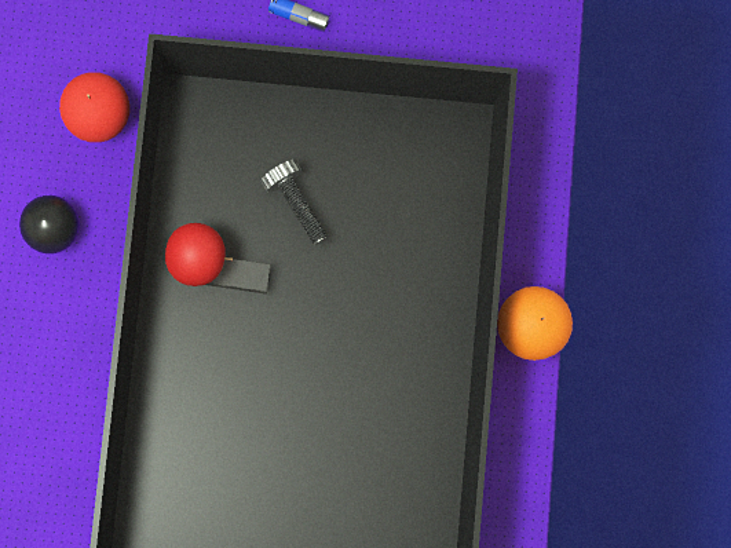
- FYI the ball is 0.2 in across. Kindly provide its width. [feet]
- 0.2 in can't be right. It looks like about 0.2ft.
